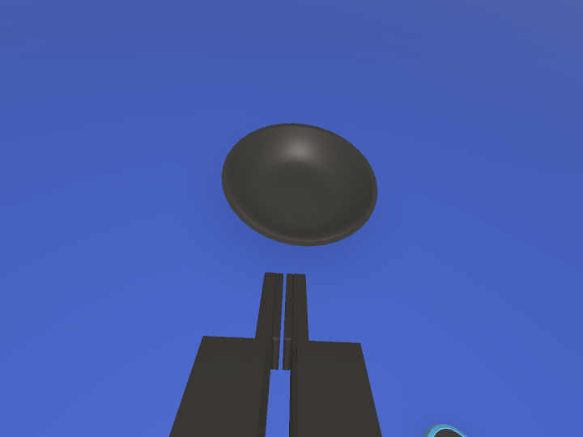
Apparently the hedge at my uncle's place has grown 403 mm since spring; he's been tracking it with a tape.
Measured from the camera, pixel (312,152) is 254 mm away.
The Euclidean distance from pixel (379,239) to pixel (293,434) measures 183 mm.
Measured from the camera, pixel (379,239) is 233 mm away.
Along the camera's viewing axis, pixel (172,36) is 327 mm out.
